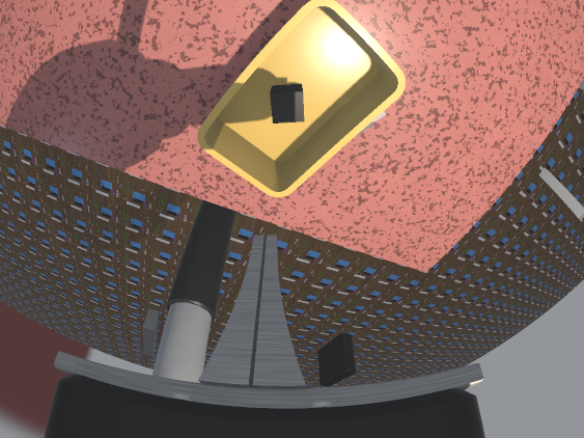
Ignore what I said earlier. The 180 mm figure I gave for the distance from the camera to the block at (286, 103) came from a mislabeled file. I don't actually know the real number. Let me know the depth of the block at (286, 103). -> 219 mm.
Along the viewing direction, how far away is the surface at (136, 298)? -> 2156 mm.
